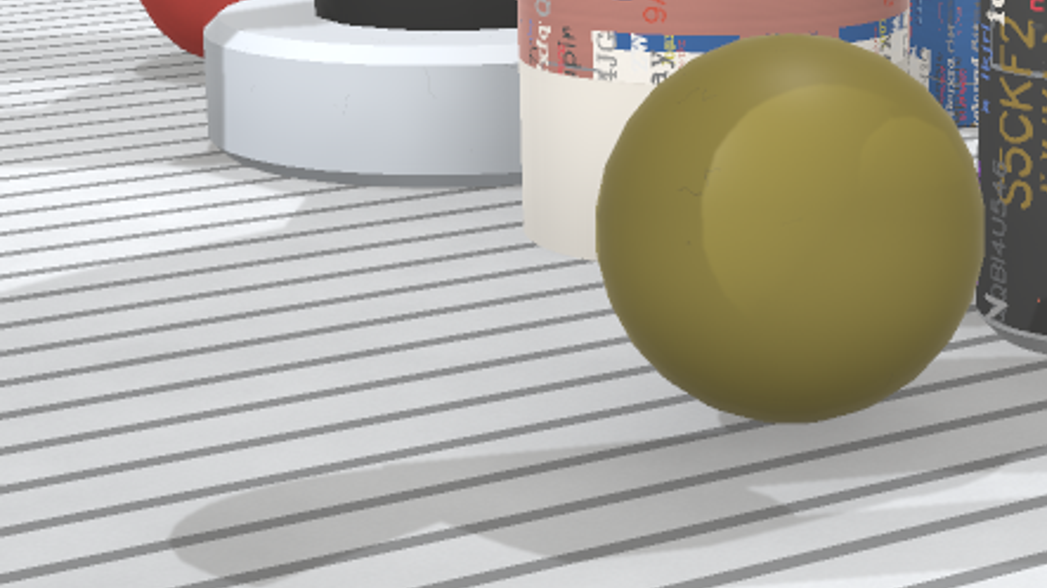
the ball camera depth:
425 millimetres
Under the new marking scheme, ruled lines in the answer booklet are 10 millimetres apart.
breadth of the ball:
65 millimetres
